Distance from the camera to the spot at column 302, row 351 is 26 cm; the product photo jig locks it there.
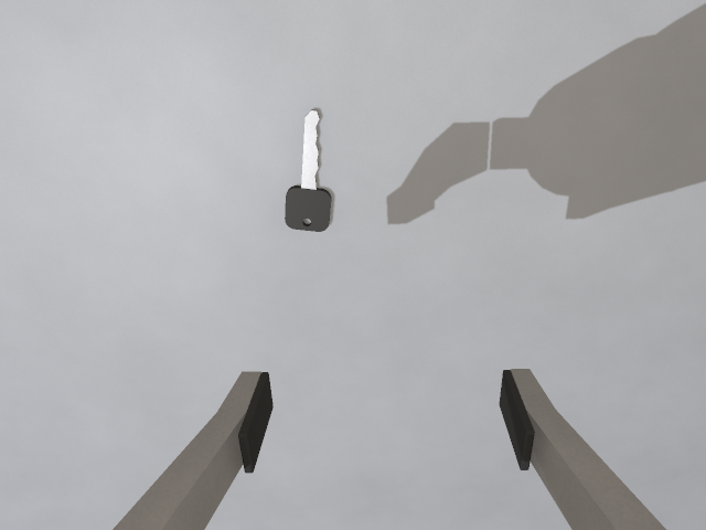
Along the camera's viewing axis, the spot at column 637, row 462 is 30 cm out.
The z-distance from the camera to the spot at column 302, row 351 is 26 cm.
